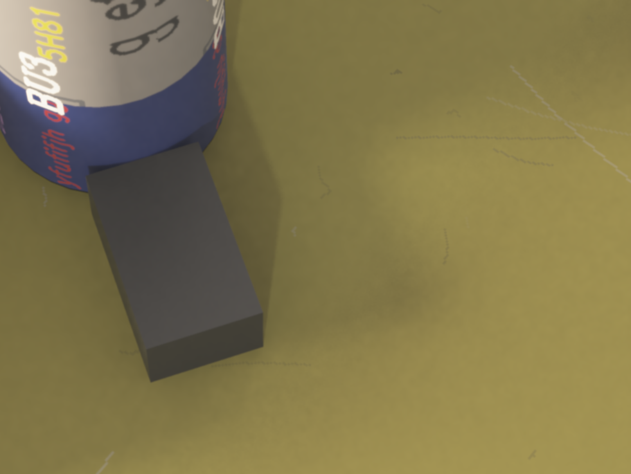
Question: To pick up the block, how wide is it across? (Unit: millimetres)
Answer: 33mm

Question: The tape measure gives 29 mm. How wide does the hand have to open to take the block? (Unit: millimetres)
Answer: 29mm

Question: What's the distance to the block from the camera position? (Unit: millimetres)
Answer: 495mm

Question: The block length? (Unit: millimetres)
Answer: 50mm

